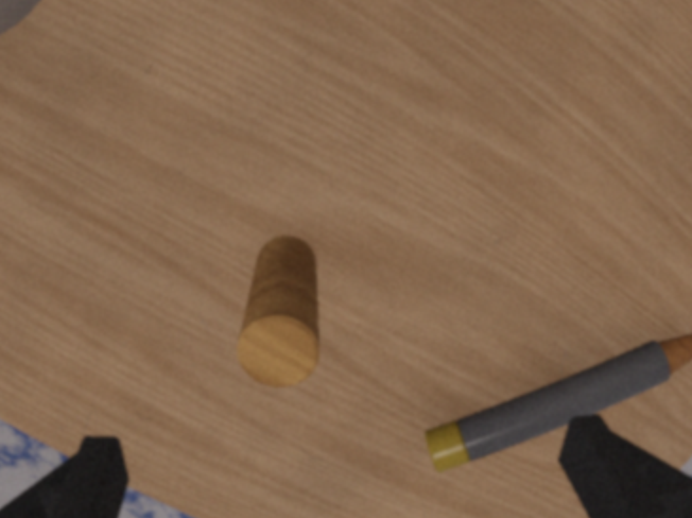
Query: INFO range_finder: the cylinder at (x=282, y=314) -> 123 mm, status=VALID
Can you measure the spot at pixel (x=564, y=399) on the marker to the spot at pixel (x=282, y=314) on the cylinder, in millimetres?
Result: 111 mm
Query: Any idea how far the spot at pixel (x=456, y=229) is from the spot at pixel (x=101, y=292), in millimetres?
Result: 112 mm
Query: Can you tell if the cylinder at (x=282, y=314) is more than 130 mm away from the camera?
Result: no
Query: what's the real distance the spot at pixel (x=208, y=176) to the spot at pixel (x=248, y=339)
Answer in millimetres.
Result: 62 mm
